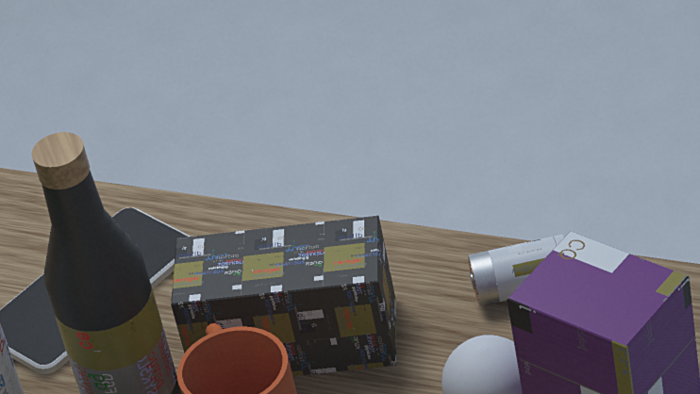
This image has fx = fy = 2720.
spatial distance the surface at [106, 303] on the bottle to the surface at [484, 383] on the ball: 23 cm
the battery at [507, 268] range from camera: 170 cm
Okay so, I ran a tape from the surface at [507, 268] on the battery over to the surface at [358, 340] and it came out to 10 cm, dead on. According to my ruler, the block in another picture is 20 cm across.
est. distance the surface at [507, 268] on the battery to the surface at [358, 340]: 10 cm
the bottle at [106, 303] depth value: 151 cm
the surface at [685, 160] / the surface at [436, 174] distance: 25 cm
